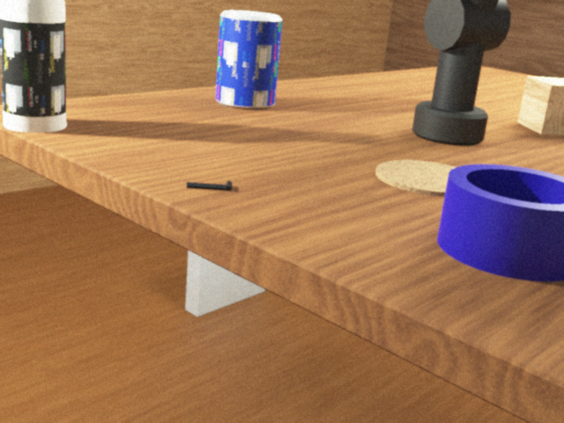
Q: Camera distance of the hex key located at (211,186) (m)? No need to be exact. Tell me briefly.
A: Roughly 0.57 meters.
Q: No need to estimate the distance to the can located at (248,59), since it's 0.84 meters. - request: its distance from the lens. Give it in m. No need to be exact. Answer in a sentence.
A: It's 0.84 meters away.
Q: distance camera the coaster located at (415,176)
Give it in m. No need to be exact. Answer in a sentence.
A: That's 0.64 meters.
